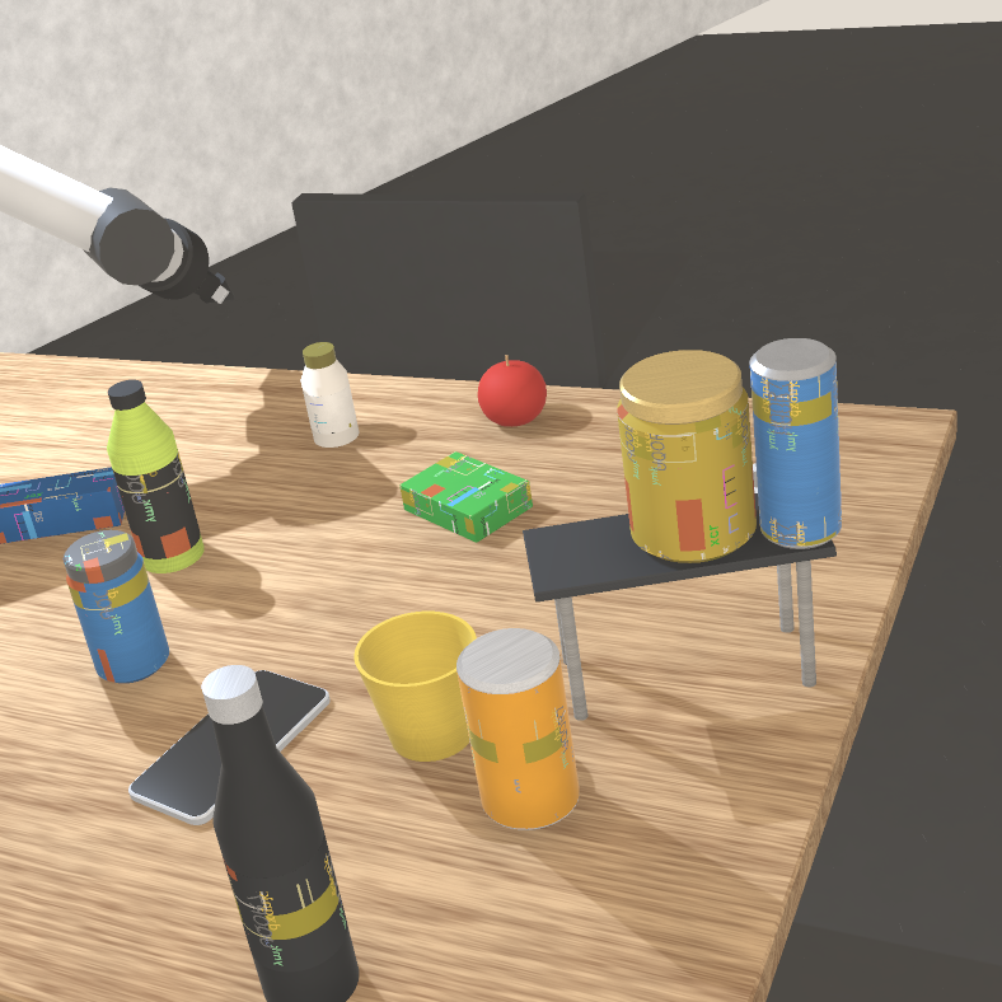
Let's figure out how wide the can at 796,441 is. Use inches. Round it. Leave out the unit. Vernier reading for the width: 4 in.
4
